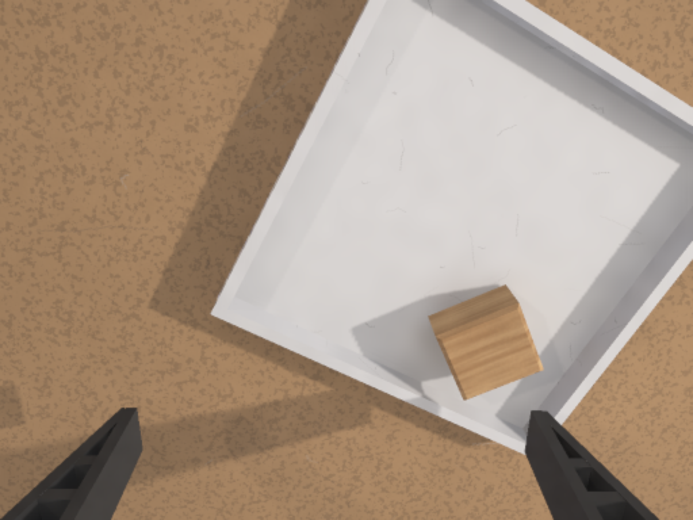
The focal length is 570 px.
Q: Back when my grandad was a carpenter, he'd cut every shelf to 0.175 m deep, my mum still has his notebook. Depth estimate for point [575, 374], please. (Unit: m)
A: 0.178 m.
